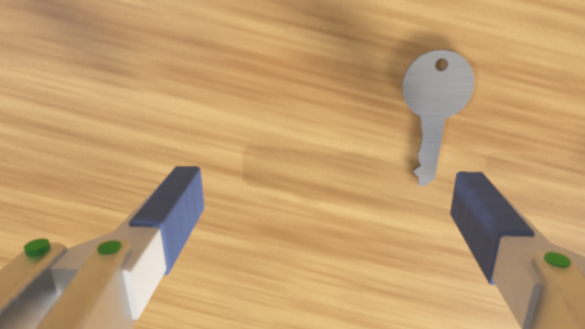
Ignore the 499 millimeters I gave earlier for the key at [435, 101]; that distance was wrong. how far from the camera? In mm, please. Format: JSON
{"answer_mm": 133}

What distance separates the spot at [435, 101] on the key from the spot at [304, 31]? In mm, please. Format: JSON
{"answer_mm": 48}

